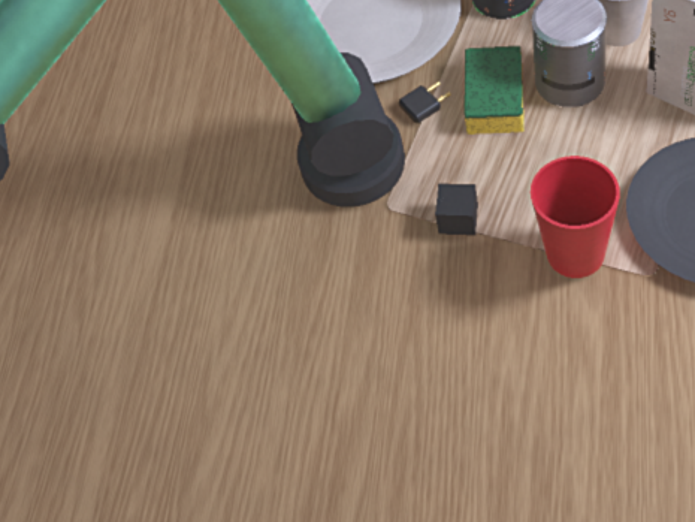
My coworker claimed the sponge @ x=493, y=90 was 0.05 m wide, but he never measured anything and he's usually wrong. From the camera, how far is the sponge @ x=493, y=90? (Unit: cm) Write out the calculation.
Actual size ≈ 5.9 cm
Opposite edges: (466, 90), (522, 89)
Size in pixels = √((522 - 466)² + (90 - 89)²) = 56 px
Focal length ≈ 1220 px
Depth = focal length · actual size / size in pixels = 1220 · 5.9 / 56 = 128.5 cm
